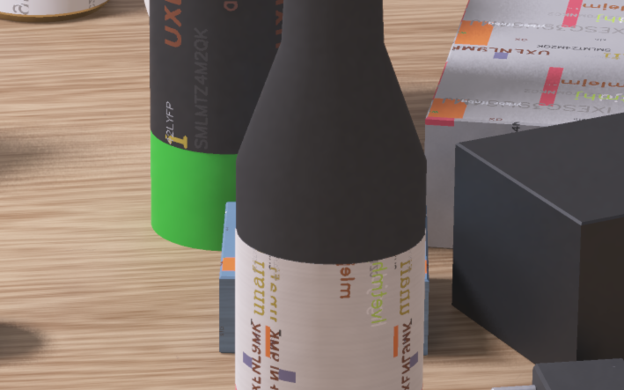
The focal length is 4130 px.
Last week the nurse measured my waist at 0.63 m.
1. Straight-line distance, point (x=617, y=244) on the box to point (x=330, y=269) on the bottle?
0.2 m
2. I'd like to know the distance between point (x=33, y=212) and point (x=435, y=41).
0.26 m
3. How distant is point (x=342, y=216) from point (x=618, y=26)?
0.42 m
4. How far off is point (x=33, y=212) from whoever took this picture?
1.63 m
